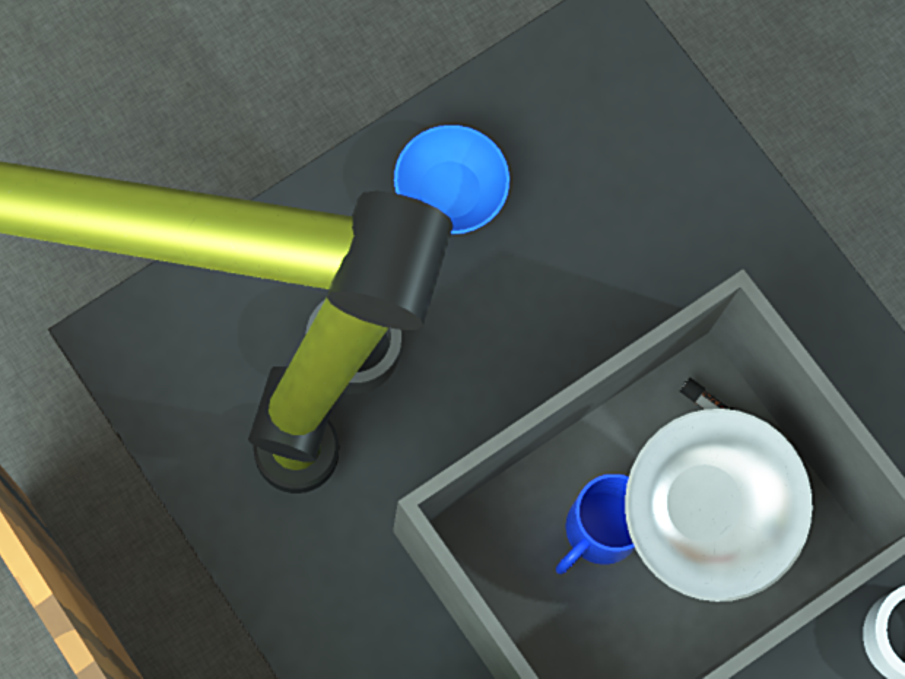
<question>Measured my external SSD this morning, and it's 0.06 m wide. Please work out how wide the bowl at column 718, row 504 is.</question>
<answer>0.18 m</answer>
